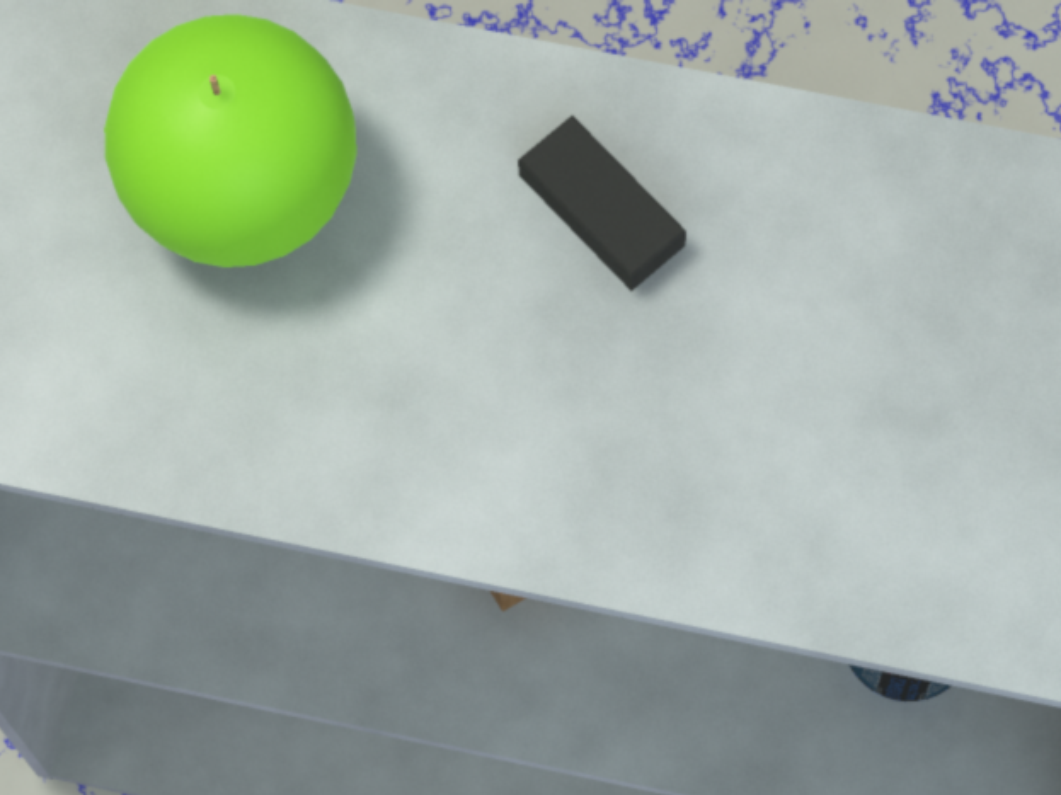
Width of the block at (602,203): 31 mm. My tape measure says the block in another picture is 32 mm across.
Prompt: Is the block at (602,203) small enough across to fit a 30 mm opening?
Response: No.

